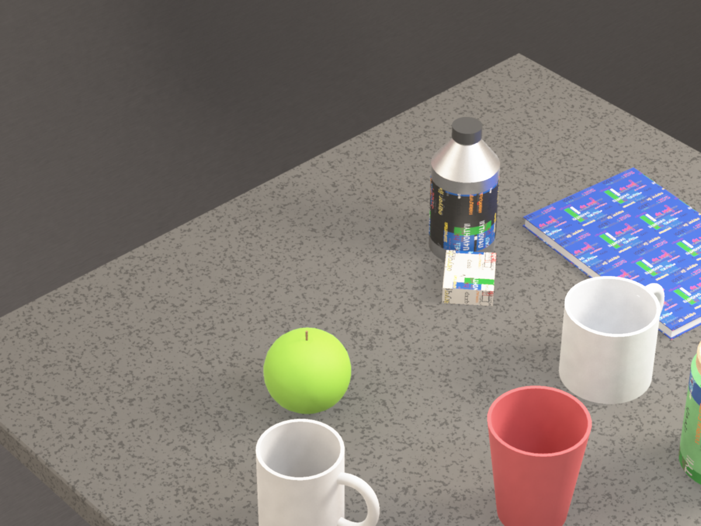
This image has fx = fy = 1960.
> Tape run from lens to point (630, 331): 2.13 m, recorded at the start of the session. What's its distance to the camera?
2.13 m
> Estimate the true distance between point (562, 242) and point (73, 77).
2.26 m
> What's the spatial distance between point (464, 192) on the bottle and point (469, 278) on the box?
0.1 m
